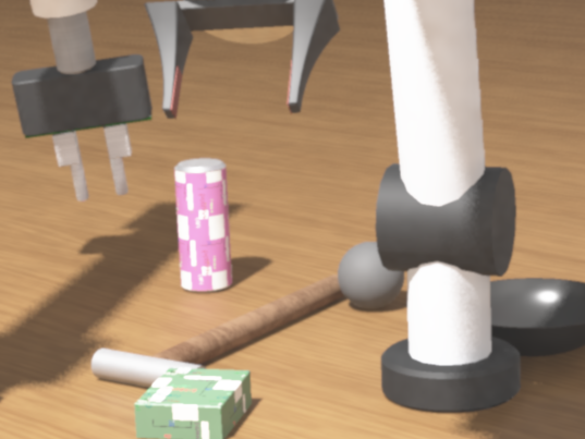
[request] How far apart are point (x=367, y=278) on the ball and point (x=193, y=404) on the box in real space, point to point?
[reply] 35.5 cm
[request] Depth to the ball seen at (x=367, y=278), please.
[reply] 170.6 cm
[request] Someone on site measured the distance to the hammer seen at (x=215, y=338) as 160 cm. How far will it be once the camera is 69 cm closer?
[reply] 91 cm
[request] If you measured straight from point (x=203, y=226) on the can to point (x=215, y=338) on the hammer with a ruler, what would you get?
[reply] 22.9 cm
